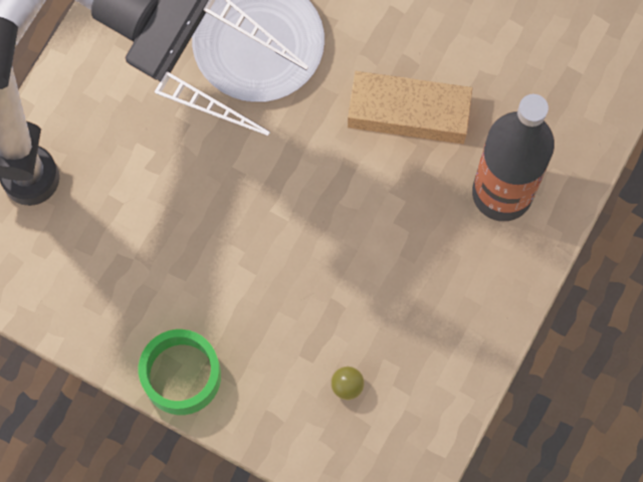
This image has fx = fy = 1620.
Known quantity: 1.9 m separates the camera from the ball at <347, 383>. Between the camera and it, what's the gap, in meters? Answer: 1.9 m
